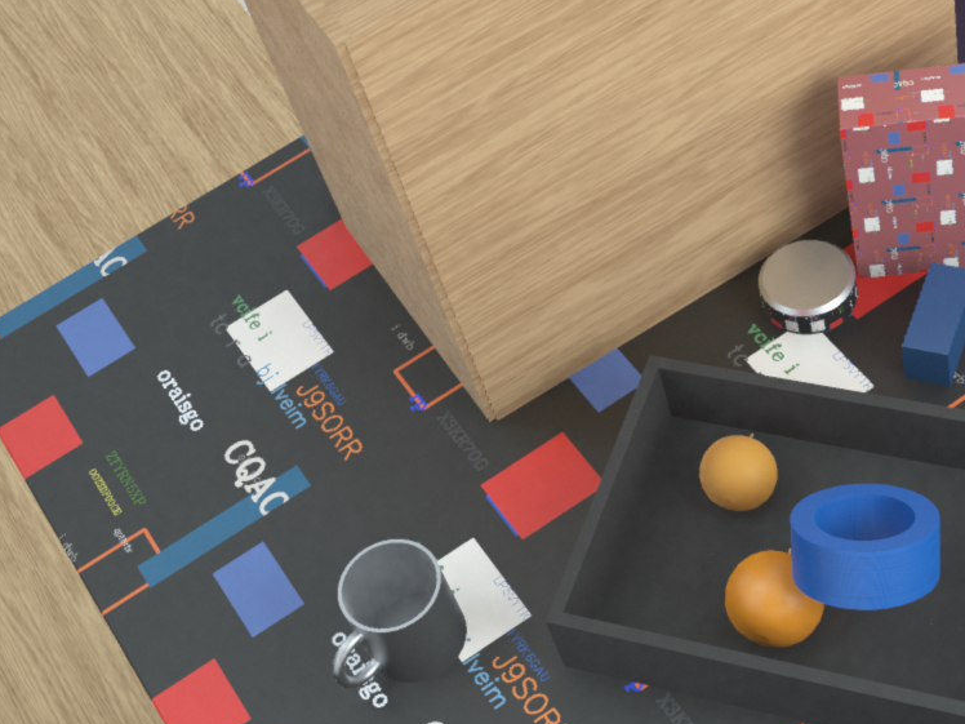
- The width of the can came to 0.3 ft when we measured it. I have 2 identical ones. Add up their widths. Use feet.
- 0.6 ft
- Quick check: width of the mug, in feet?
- ~0.3 ft
